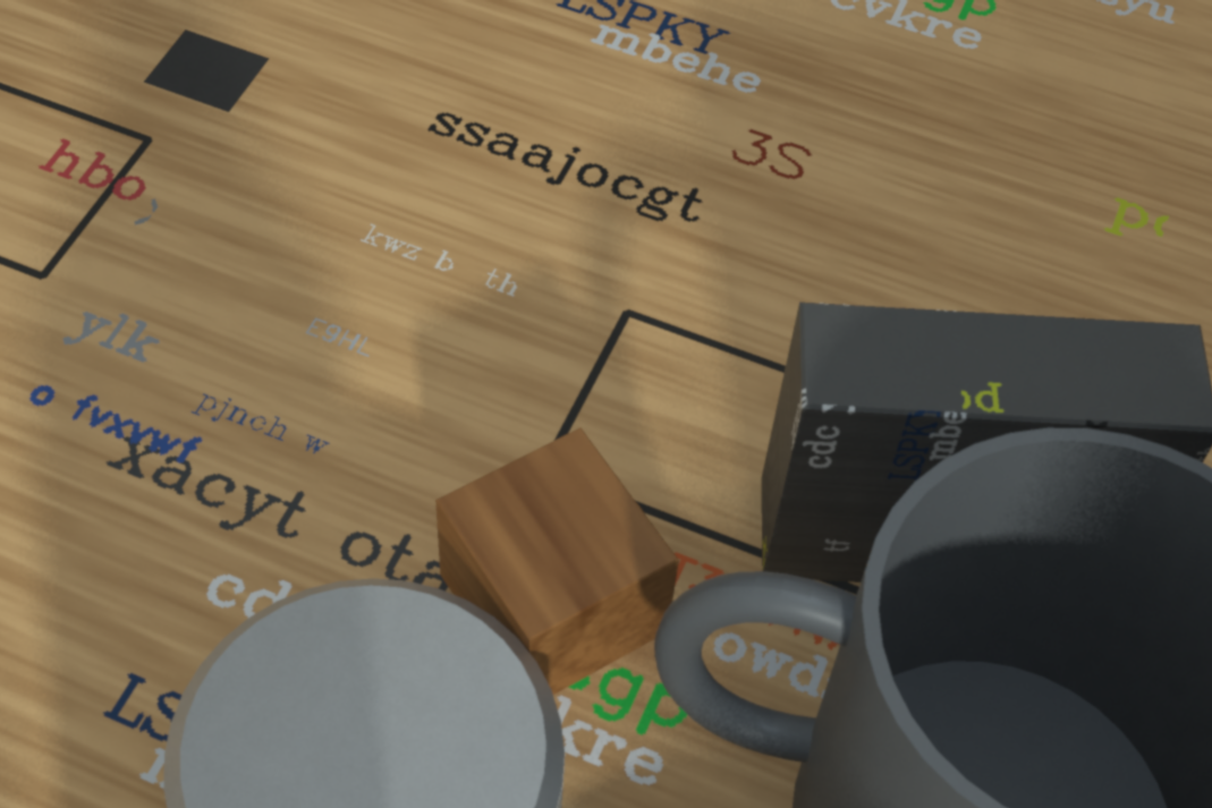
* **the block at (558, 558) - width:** 4.2 cm.
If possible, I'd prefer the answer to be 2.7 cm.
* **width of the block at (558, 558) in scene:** 4.2 cm.
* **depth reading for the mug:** 41.9 cm.
